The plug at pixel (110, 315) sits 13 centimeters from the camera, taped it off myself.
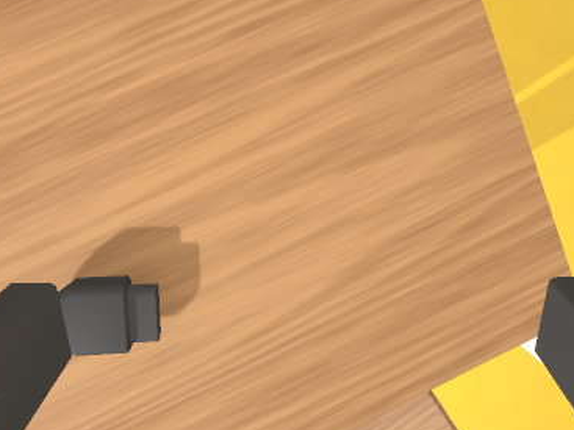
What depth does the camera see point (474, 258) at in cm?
15 centimeters.
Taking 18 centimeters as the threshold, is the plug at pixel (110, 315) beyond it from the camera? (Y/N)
N.
